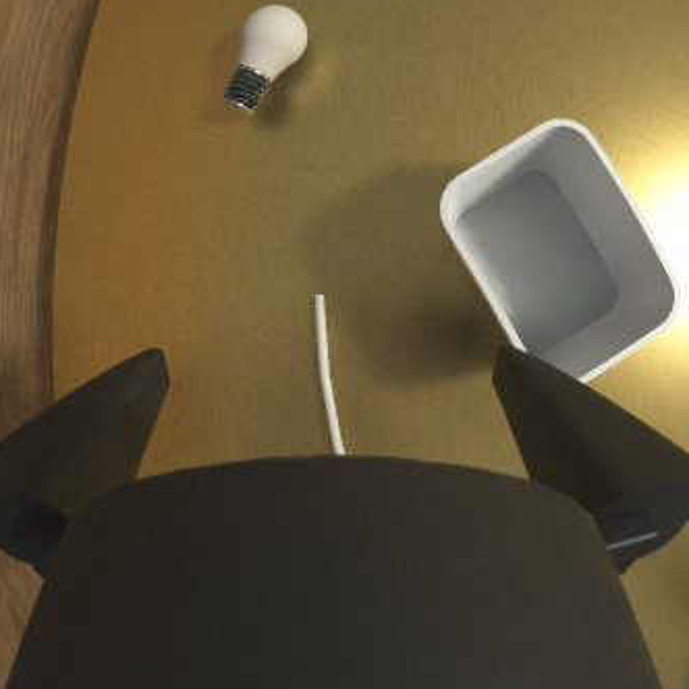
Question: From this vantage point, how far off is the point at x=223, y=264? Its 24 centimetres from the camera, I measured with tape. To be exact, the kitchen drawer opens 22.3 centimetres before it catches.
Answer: 24 centimetres

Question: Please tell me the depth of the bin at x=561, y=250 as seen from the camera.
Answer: 19.1 centimetres

